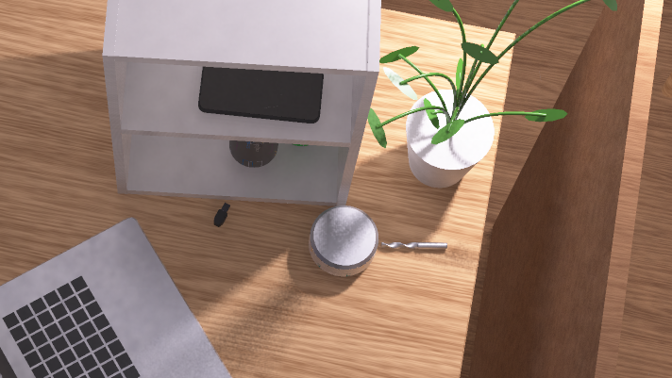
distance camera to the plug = 1.98m.
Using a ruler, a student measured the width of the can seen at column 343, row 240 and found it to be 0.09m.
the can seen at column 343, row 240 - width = 0.09m.
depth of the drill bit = 2.09m.
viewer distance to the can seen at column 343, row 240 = 2.06m.
